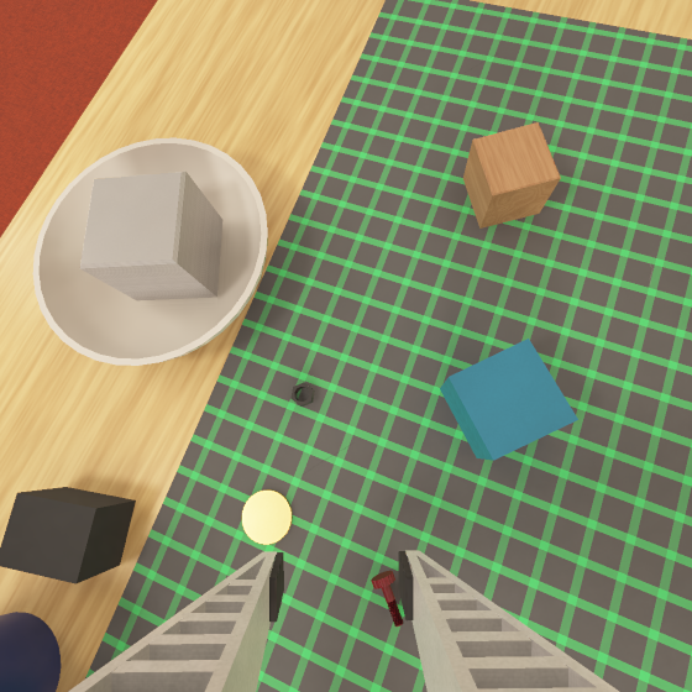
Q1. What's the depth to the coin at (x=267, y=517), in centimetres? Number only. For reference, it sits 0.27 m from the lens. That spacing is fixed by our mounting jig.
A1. 27

